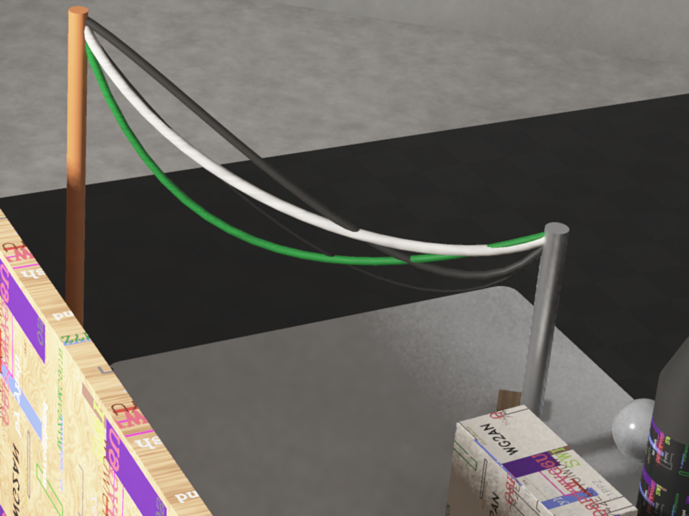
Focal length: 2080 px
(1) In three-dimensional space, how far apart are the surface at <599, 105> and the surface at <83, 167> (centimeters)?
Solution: Straight line: 289 cm.
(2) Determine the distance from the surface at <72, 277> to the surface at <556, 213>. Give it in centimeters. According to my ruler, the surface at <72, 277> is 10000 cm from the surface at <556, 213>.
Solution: About 67 cm, going by the photo. Is 10000 cm a typo?
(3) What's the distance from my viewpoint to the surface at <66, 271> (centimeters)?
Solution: Roughly 184 cm from the viewpoint.
